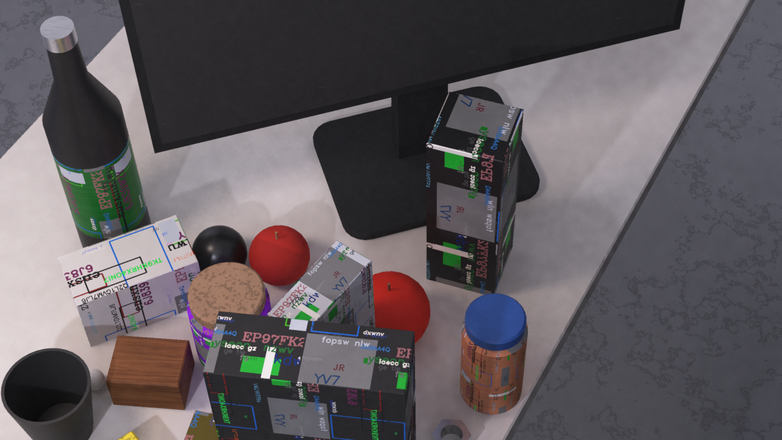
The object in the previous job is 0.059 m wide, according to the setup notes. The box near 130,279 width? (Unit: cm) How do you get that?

Distance from the camera ≈ 134.9 cm
Edges: (74, 302), (196, 256)
Span in the image = √((196 - 74)² + (302 - 256)²) = 130 px
Focal length ≈ 1390 px
Actual span = distance from the camera · span in the image / focal length = 134.9 · 130 / 1390 = 12.6 cm
